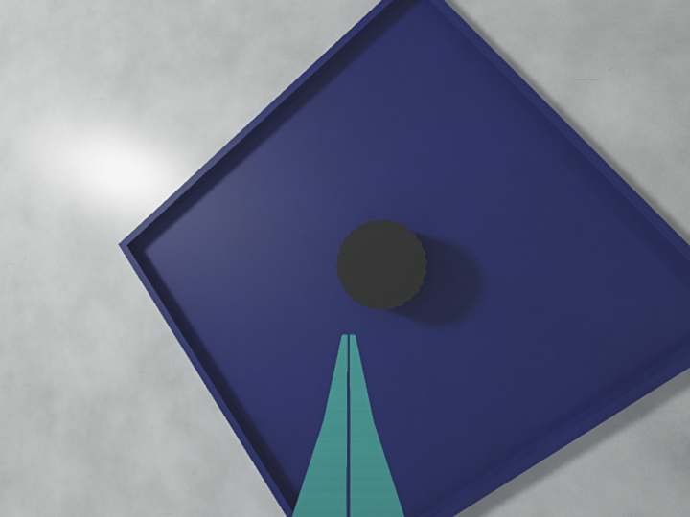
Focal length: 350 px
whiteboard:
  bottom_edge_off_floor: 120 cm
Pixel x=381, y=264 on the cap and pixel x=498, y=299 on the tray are 8 cm apart.
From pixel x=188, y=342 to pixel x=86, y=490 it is 17 cm.
